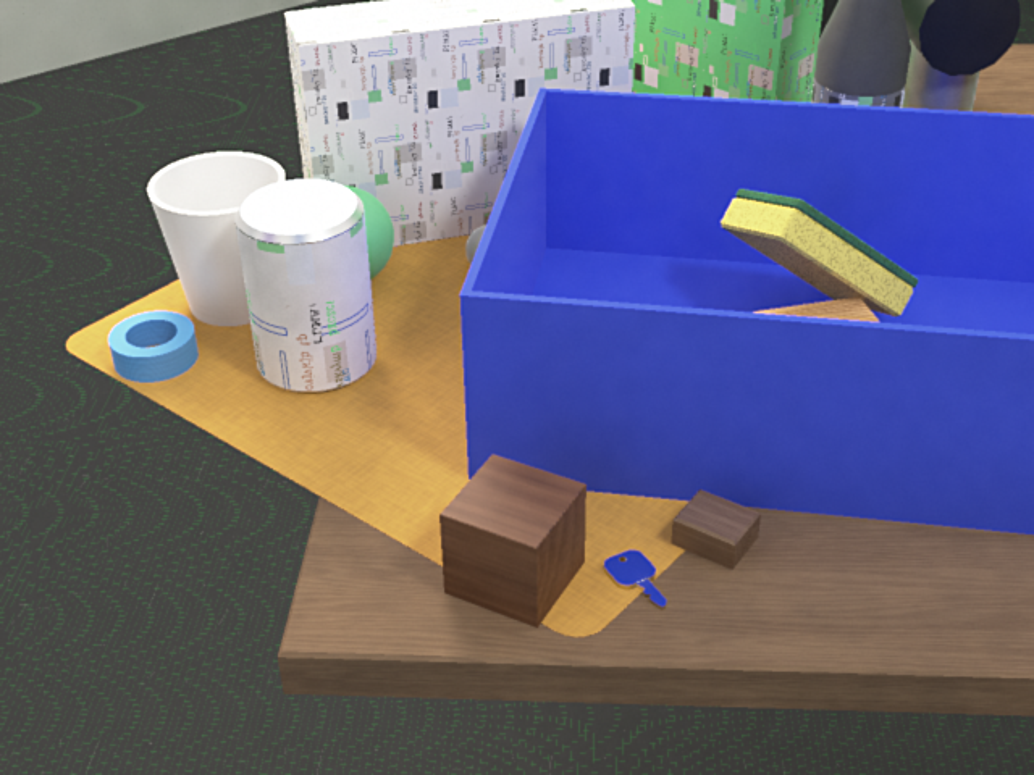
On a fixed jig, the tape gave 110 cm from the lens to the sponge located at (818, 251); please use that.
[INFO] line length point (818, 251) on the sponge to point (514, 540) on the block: 38.8 cm.
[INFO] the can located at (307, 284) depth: 107 cm.
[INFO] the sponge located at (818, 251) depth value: 110 cm.
